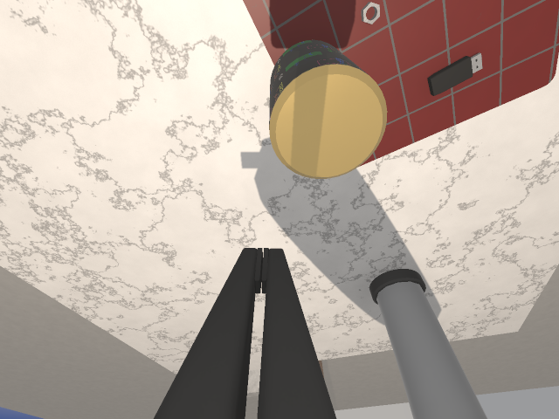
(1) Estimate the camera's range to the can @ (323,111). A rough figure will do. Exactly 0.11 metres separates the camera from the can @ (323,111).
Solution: 0.11 metres.
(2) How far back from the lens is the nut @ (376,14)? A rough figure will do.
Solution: 0.15 metres.
